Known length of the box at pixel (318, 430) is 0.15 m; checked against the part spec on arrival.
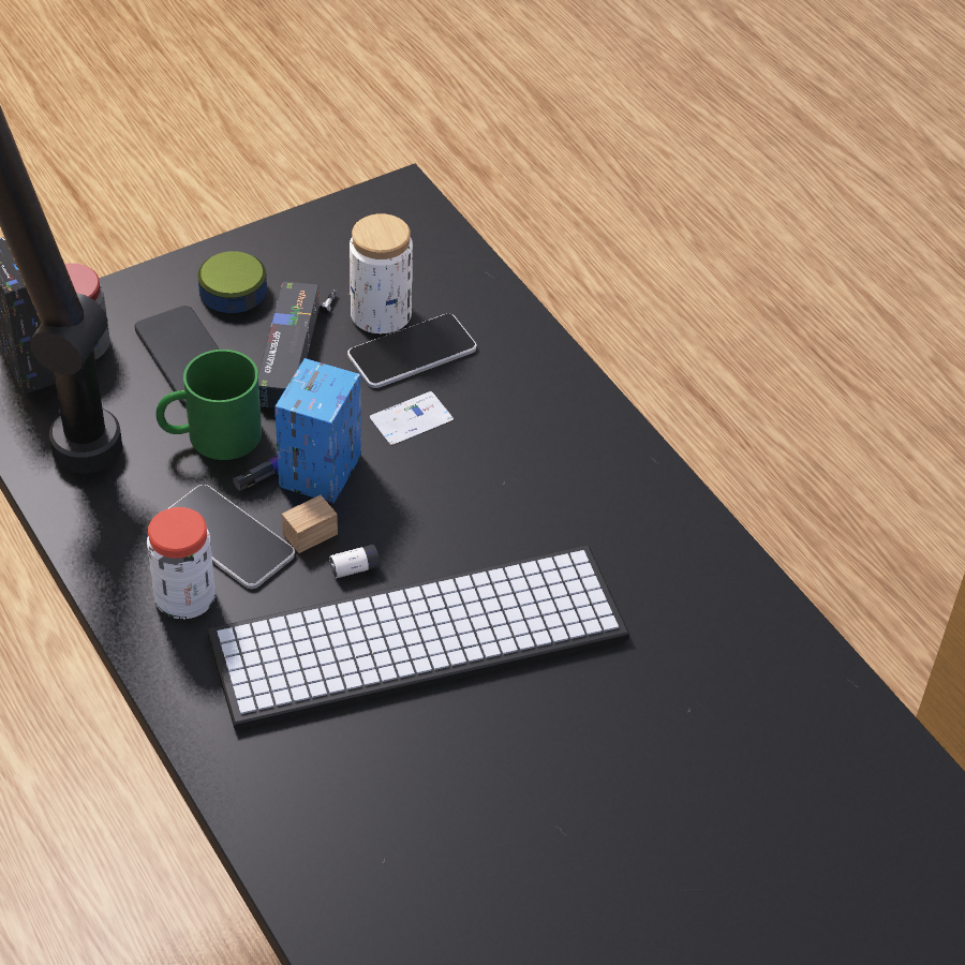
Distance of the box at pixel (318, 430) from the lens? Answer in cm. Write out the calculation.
Physical span = 15.0 cm (from the question)
Edge pixels: (317, 362), (317, 495)
Span in pixels = 495 - 362 = 133 px
Focal length ≈ 2030 px
Distance from the camera = focal length · physical span / span in pixels = 2030 · 15.0 / 133 = 228.9 cm
